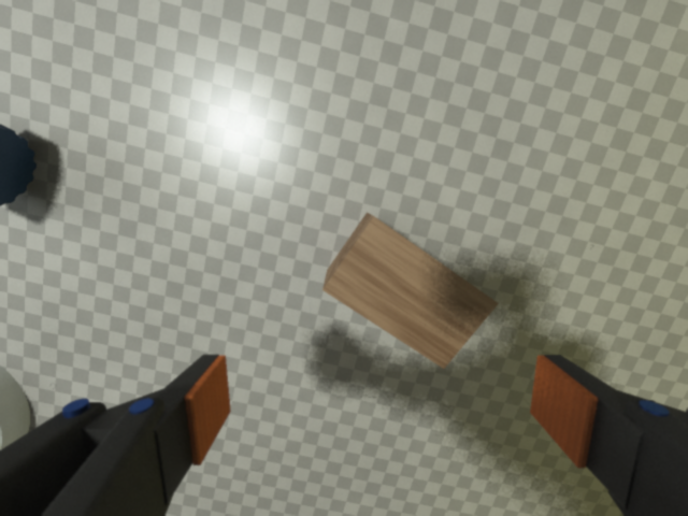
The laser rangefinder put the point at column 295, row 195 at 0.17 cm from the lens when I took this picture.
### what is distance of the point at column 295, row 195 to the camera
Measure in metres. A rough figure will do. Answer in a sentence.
I think there's been a mix-up: it looks like 0.17 m, not 0.17 cm.

